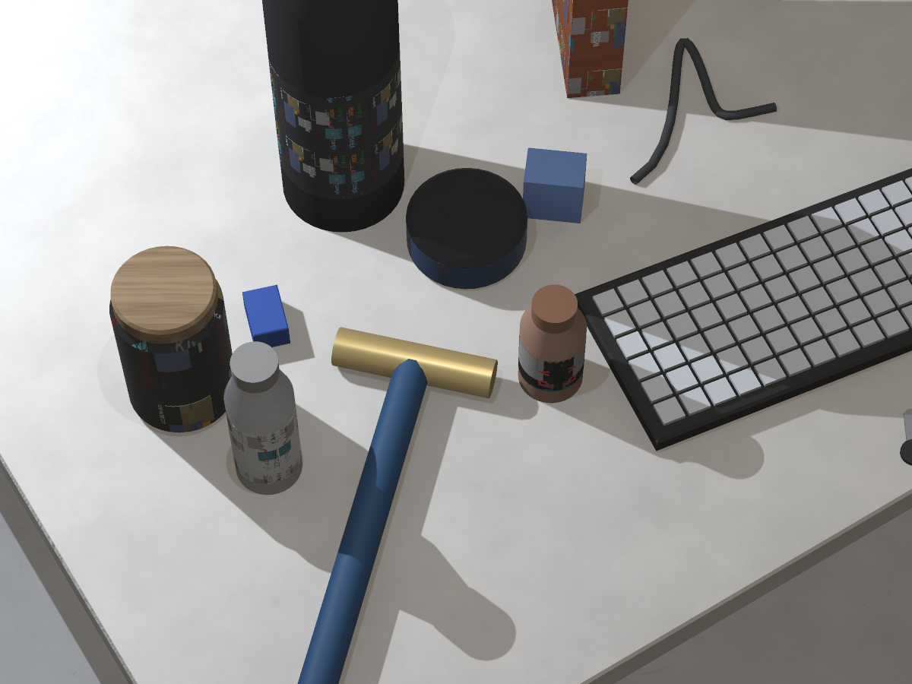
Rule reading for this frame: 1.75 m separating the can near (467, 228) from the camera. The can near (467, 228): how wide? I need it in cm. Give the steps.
Distance from the camera = 175.0 cm (as stated)
Opposite edges: (406, 228), (527, 228)
Span in pixels = 527 - 406 = 121 px
Focal length: about 2360 px
Real span = distance from the camera * span in pixels / focal length = 175.0 * 121 / 2360 = 9.0 cm
